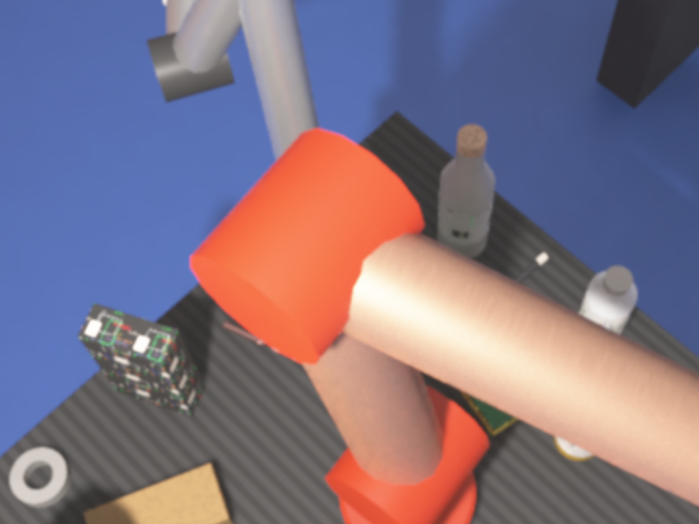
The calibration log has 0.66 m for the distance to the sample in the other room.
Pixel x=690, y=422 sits 0.75 m from the camera.
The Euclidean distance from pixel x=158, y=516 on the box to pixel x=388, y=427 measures 0.37 m.
